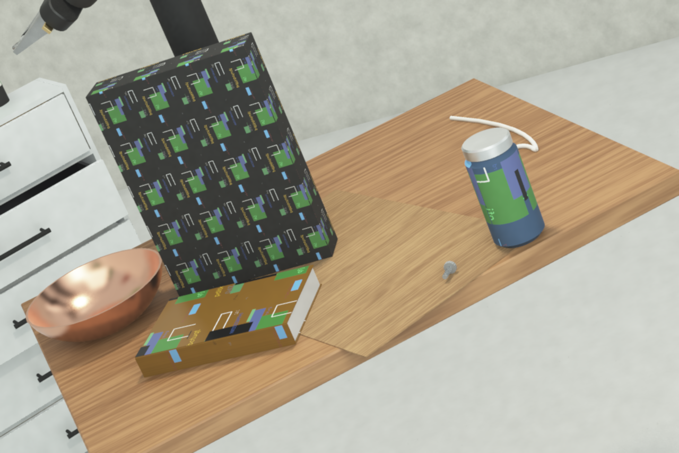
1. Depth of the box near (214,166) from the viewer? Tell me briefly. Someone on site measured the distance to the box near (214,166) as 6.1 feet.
The camera is 6.1 feet from the box near (214,166).
